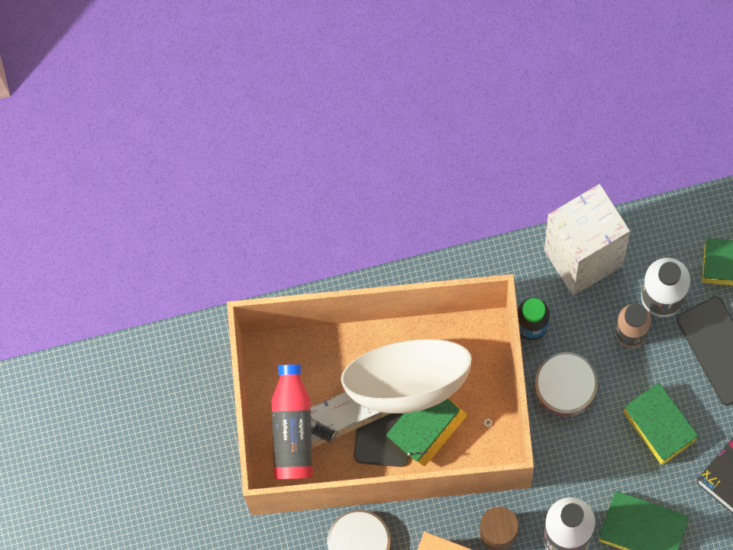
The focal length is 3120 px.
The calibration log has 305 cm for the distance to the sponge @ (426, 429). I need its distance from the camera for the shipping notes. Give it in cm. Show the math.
Depth = 305.0 cm (as stated)
No estimate is needed, so the answer is 305.0 cm.
